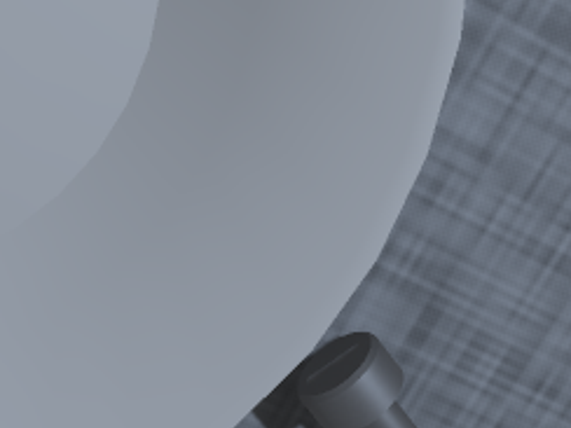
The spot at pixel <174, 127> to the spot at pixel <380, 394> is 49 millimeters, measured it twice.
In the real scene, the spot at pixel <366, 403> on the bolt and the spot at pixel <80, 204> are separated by 51 millimeters, point to point.
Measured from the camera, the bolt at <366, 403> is 133 millimeters away.
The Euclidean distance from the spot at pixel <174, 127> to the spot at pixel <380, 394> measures 49 millimeters.
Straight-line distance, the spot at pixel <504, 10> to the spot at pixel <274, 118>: 40 millimeters.
